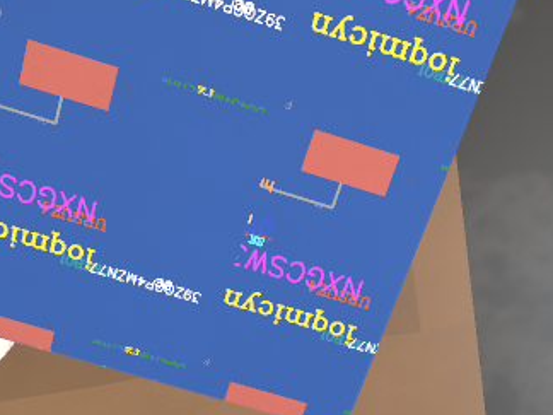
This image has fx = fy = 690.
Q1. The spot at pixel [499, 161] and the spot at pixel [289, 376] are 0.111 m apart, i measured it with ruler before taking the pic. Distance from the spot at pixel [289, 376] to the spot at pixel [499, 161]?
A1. I get 0.111 m.

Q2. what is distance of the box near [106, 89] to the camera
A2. That's 0.127 m.

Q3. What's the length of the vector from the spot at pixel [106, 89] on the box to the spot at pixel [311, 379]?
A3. I get 0.071 m.

